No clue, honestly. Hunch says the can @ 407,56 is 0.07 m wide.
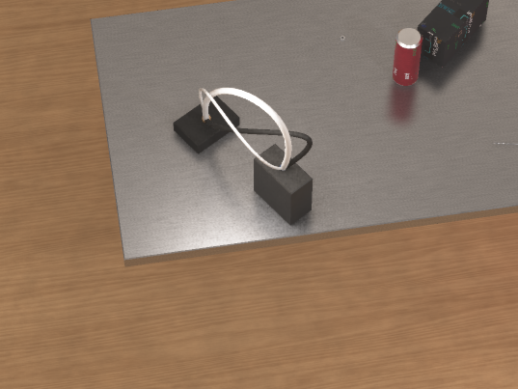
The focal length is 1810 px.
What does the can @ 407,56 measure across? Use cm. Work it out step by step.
Distance ≈ 365.1 cm
Endpoints: (395, 55), (420, 58)
Span in pixels = √((420 − 395)² + (58 − 55)²) = 25 px
Real span = distance × span in pixels / focal length = 365.1 × 25 / 1810 = 5.0 cm
